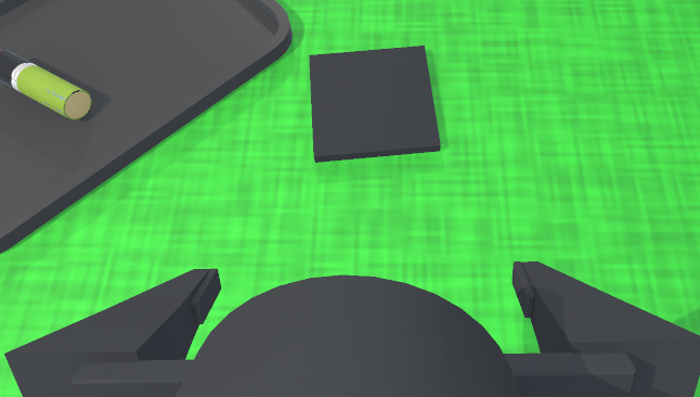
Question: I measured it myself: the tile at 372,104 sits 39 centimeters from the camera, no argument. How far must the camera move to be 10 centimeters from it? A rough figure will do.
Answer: 29 centimeters

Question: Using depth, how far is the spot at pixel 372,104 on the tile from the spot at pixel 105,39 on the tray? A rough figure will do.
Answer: 23 centimeters

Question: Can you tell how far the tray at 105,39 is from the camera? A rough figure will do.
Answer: 44 centimeters

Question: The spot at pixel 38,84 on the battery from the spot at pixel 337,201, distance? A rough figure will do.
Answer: 24 centimeters

